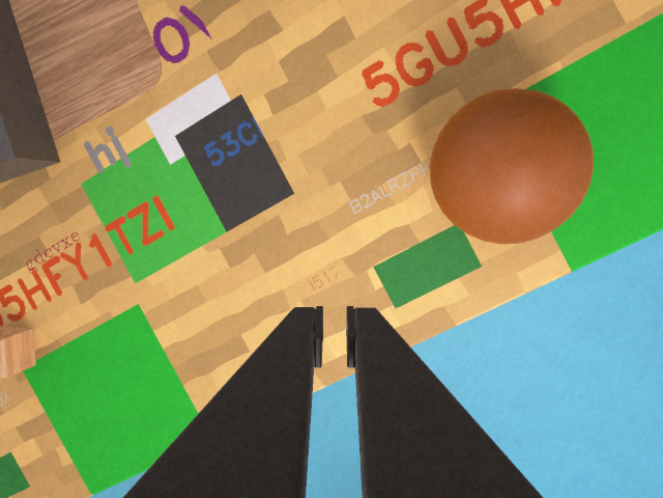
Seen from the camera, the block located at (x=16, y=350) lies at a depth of 0.307 m.
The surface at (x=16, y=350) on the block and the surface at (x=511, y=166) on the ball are 0.319 m apart.
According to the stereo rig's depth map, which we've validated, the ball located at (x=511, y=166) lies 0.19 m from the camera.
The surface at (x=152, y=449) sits 0.313 m from the camera.
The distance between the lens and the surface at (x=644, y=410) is 0.847 m.
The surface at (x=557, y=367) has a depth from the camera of 0.863 m.
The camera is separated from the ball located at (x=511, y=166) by 0.19 m.
